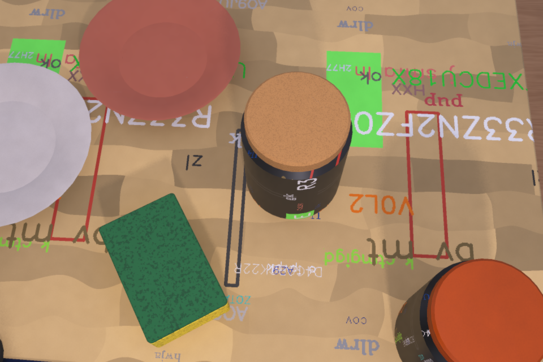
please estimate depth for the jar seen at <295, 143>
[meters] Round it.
About 0.44 metres.

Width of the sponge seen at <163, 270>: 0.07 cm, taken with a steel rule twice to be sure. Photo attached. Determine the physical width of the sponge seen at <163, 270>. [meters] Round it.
That 0.07 cm doesn't fit this picture. I'd estimate 0.07 metres.

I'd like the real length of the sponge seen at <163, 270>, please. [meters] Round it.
About 0.11 metres.

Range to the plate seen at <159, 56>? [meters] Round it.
About 0.61 metres.

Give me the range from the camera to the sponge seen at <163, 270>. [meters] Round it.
About 0.49 metres.

